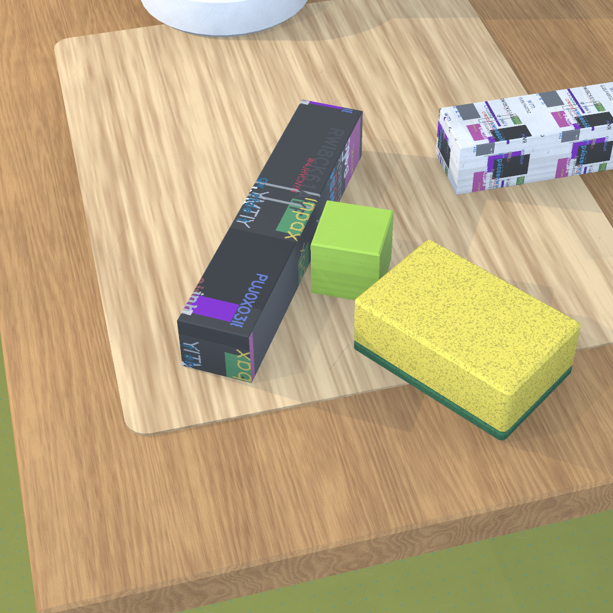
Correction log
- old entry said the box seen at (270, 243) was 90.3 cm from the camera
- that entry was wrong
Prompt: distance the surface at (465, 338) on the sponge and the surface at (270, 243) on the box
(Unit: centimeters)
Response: 12.8

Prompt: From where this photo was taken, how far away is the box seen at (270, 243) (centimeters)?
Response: 70.5

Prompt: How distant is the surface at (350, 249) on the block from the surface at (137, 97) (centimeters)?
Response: 24.9

